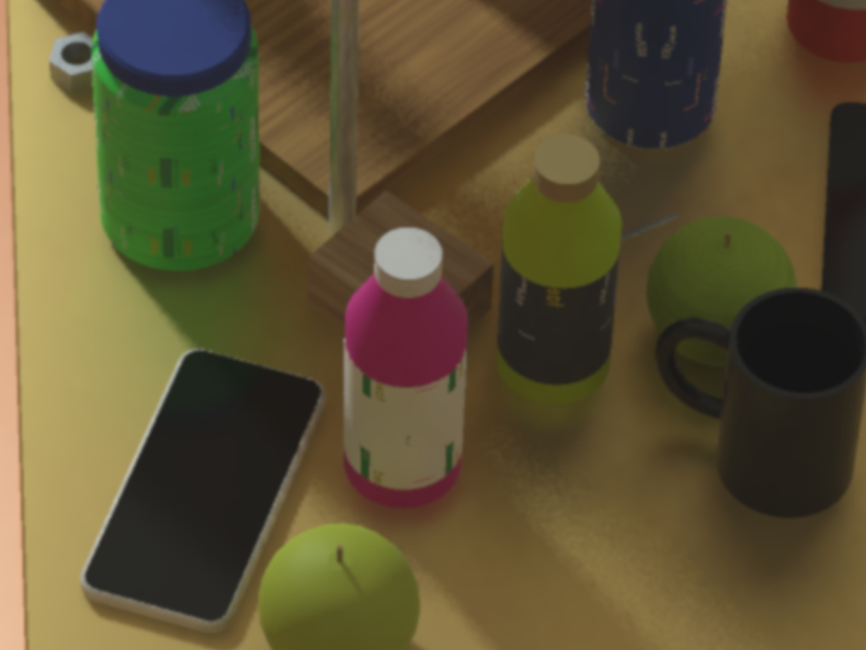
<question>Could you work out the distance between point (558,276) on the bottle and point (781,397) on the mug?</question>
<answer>12 centimetres</answer>
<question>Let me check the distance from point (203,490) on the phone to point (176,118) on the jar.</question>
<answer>17 centimetres</answer>
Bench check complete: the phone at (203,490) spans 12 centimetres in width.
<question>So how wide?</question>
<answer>12 centimetres</answer>
